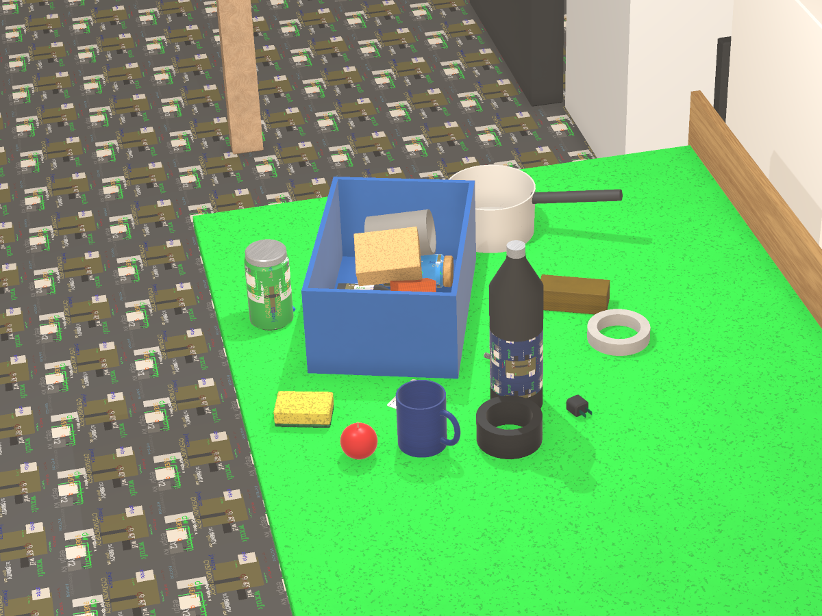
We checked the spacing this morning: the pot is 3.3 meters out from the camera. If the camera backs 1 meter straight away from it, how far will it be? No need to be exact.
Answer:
4.3 meters.
